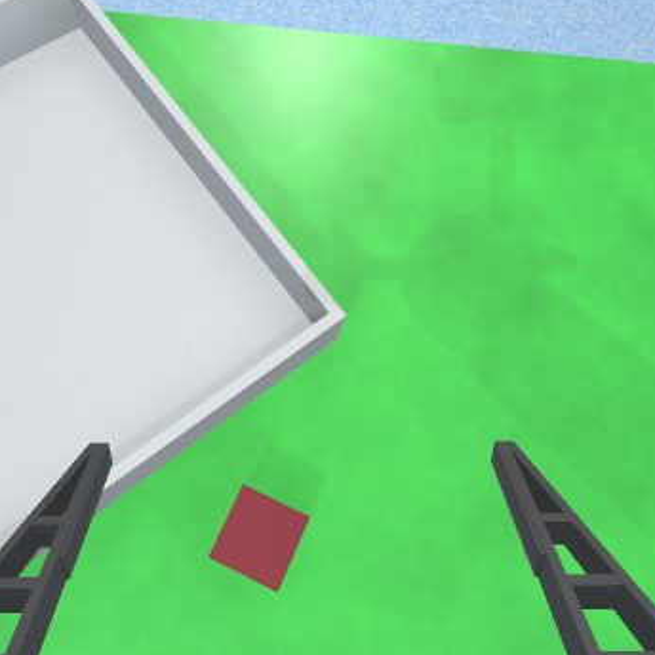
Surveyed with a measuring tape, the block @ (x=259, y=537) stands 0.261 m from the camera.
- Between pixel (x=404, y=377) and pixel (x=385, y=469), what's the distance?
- 0.048 m
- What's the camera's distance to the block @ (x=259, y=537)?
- The answer is 0.261 m.
